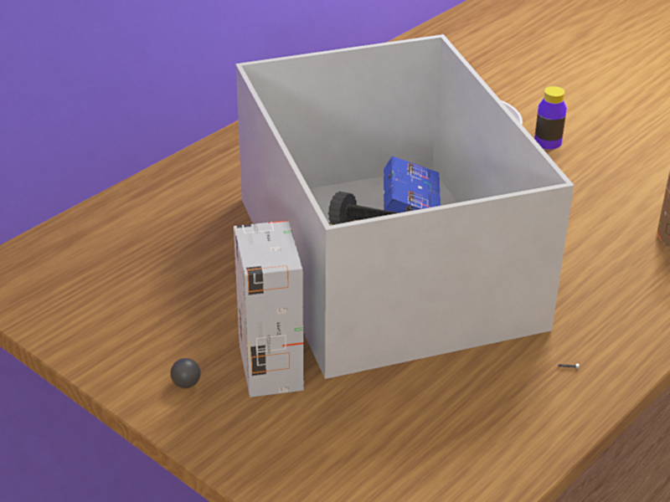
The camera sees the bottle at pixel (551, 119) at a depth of 1.85 m.
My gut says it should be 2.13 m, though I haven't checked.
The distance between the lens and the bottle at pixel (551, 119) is 1.85 m.
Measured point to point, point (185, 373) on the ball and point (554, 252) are 0.46 m apart.
